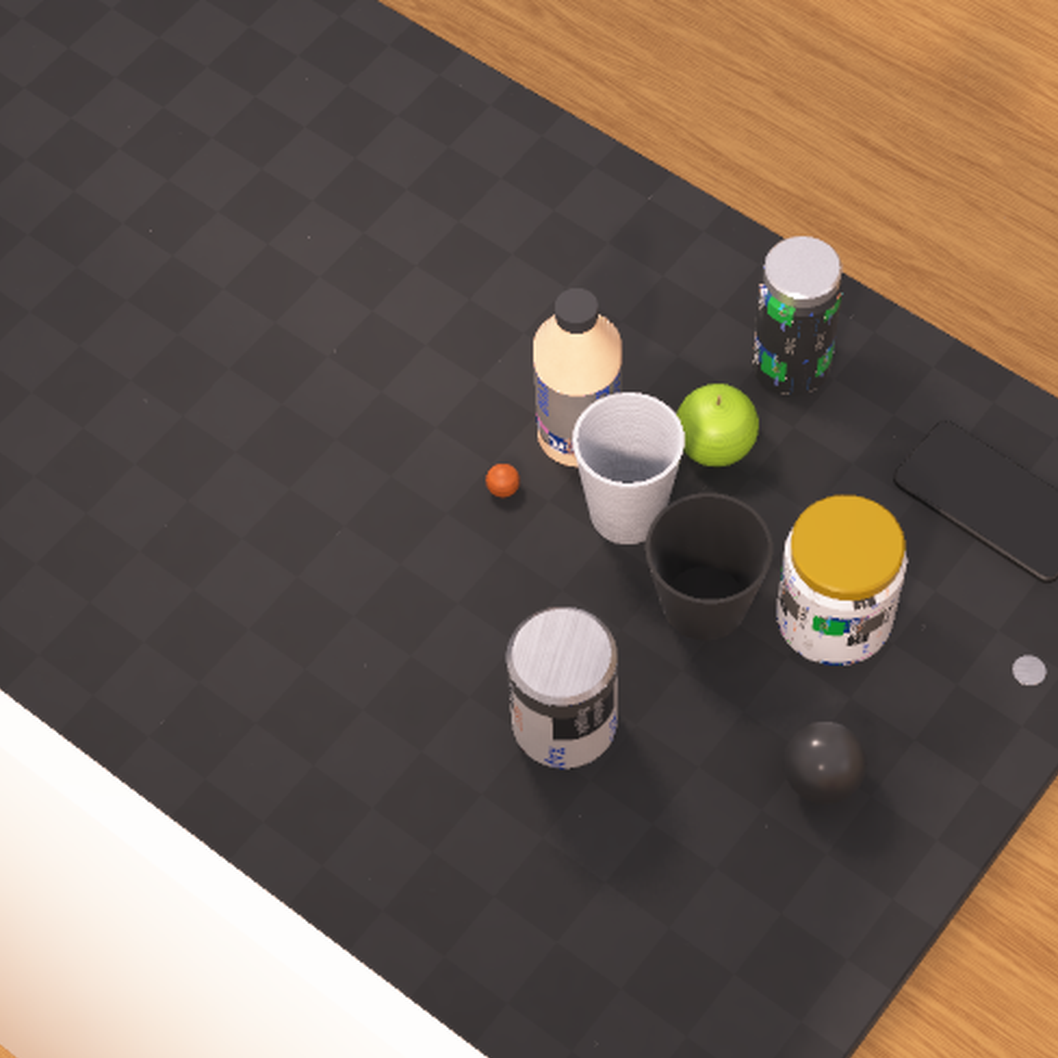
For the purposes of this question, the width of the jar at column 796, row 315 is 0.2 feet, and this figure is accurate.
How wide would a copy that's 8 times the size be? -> That comes to 1.6 feet.
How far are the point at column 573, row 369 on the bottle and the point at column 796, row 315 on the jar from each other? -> I get 0.6 feet.
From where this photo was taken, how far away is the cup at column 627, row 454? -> 5.6 feet.
